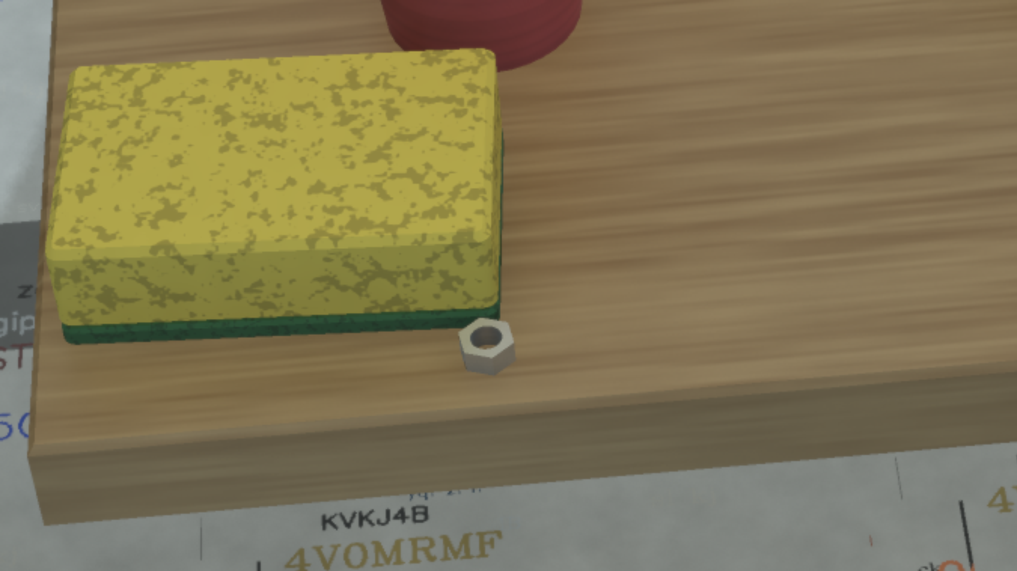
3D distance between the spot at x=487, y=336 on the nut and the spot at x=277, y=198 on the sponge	6.3 centimeters
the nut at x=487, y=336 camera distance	96.7 centimeters
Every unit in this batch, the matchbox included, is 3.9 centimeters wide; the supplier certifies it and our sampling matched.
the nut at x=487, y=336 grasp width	1.3 centimeters
